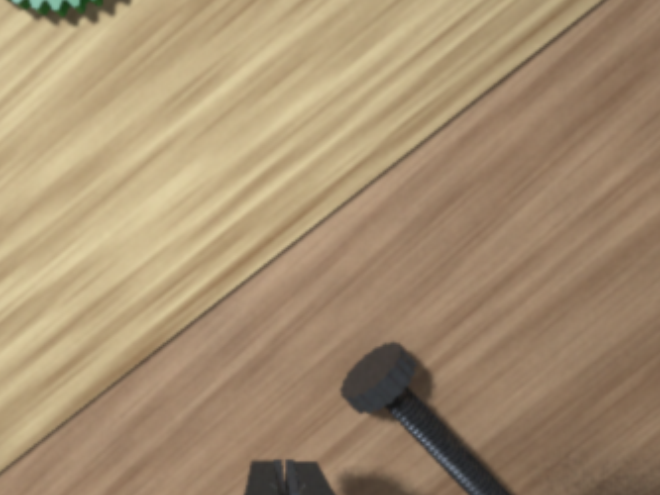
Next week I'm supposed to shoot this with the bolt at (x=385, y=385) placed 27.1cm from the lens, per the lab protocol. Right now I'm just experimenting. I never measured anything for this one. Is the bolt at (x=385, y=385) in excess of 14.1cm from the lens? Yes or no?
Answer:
yes
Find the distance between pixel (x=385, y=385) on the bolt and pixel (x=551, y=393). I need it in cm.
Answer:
6.5cm
